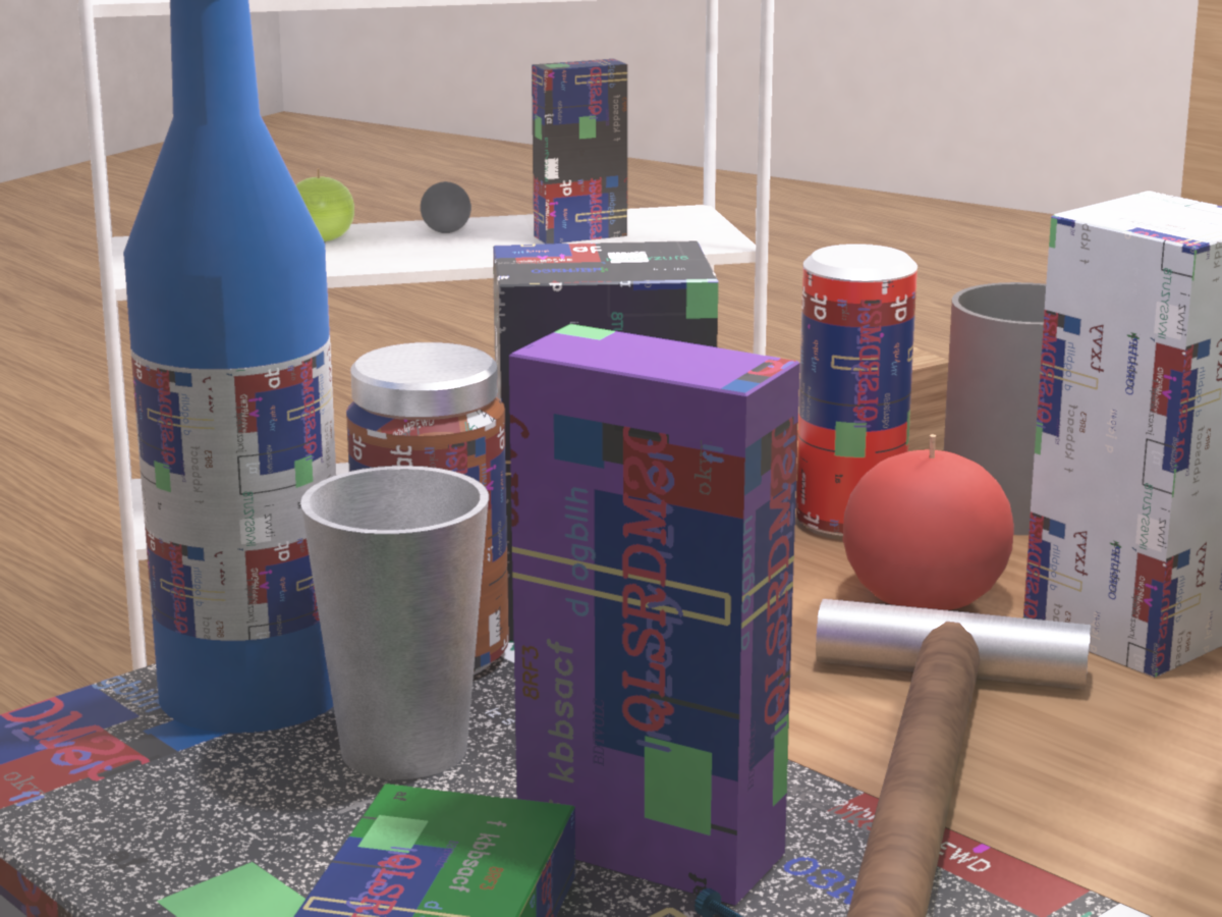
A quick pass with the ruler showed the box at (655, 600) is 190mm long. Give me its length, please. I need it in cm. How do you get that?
Actual size ≈ 19.0 cm (your figure)
No estimate is needed, so the answer is 19.0 cm.
